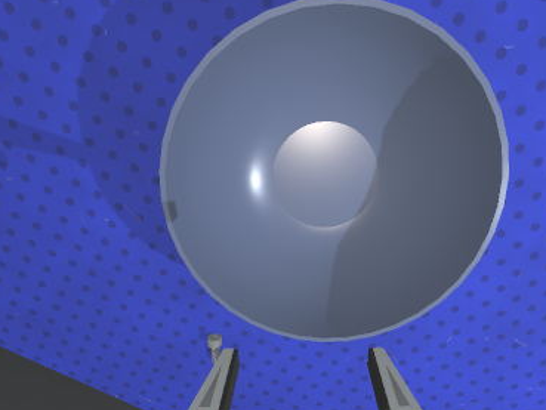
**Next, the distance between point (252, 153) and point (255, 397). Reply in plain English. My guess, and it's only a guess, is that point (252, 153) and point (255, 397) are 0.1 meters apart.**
Somewhere around 0.227 meters.

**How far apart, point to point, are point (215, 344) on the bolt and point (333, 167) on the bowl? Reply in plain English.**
The distance is about 0.173 meters.

